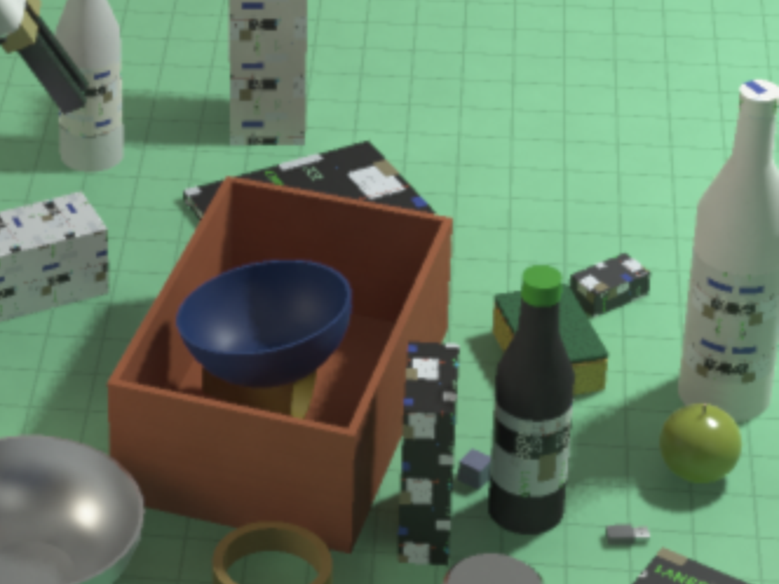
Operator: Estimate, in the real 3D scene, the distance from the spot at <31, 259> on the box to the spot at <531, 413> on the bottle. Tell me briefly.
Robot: Approximately 50 cm.
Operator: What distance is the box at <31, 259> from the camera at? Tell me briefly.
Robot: Estimated at 248 cm.
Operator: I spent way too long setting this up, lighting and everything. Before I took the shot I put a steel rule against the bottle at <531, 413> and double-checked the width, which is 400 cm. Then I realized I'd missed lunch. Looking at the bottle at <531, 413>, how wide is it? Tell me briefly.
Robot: Roughly 6 cm. The 400 cm figure must have the wrong number or unit.
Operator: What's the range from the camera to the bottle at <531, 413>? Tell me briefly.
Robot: 218 cm.
